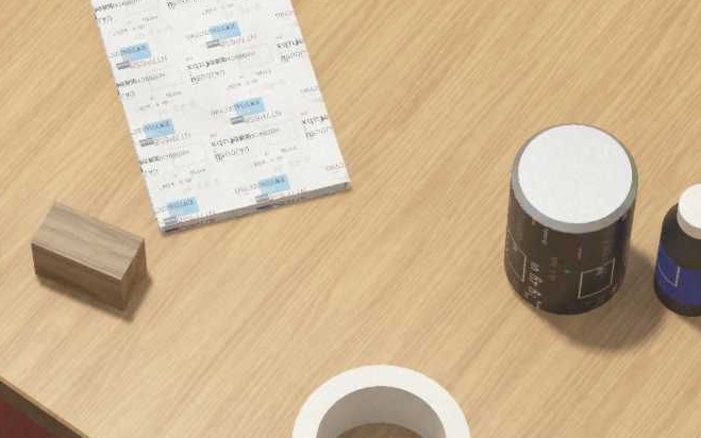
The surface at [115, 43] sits 2.33 m from the camera.
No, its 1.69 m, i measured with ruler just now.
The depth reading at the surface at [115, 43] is 1.69 m.
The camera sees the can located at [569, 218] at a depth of 1.56 m.
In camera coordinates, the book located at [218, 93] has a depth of 1.68 m.
